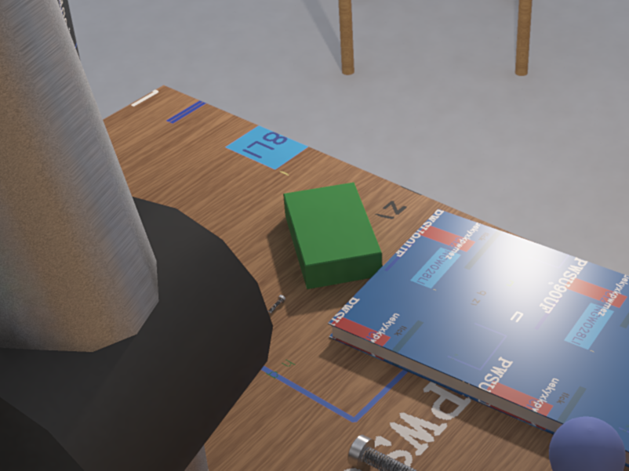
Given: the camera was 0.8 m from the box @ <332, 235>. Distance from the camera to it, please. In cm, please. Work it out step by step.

Distance from the camera = 80.0 cm, as given
So the depth is 80.0 cm.
